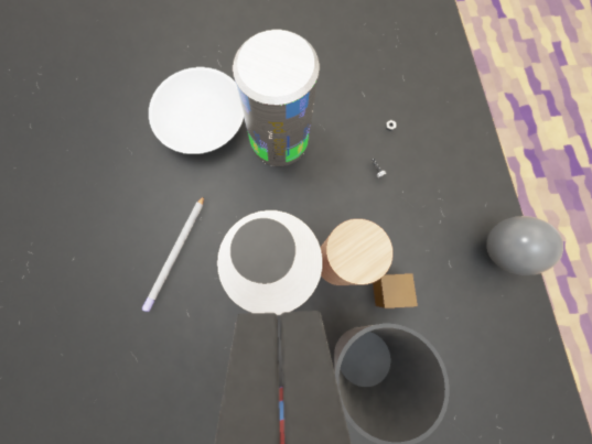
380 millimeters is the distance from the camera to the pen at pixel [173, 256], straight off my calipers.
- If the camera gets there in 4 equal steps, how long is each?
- Going by the figure you gave, it's 95 millimeters.
